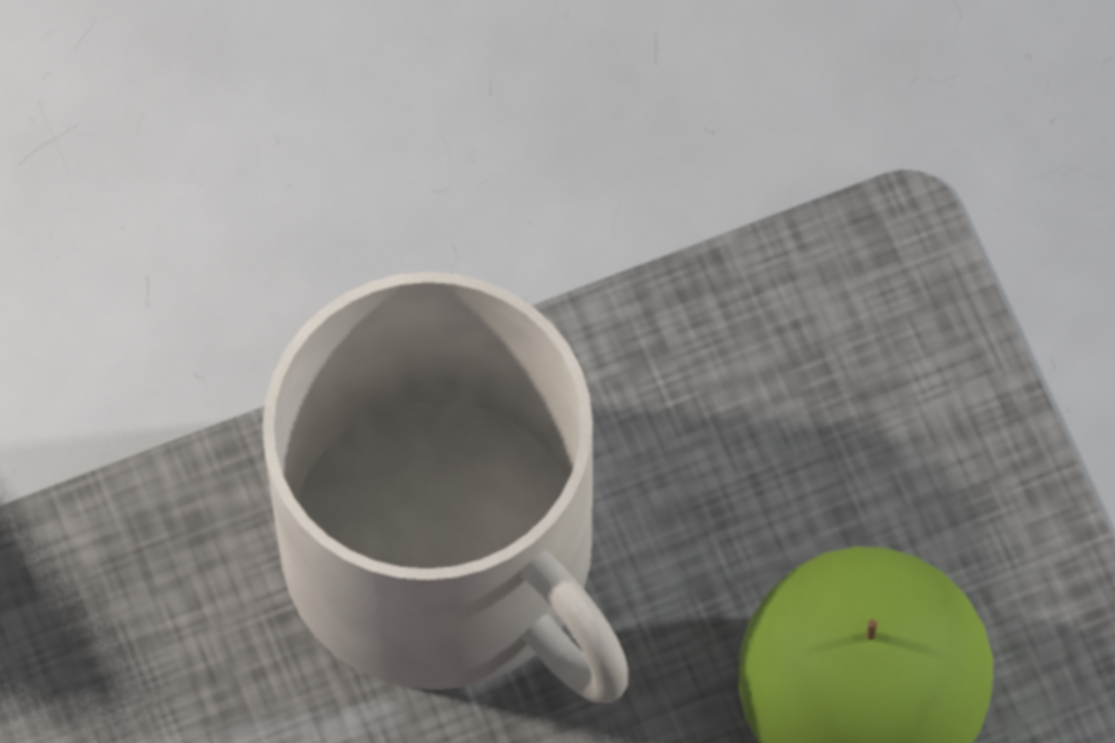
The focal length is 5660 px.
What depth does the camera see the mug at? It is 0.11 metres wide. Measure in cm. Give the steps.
Real span = 11.0 cm, as given
Opposite edges: (276, 520), (591, 476)
Span in pixels = sqrt((591 - 276)**2 + (520 - 476)**2) = 318 px
Distance from the camera = focal length * real span / span in pixels = 5660 * 11.0 / 318 = 195.8 cm
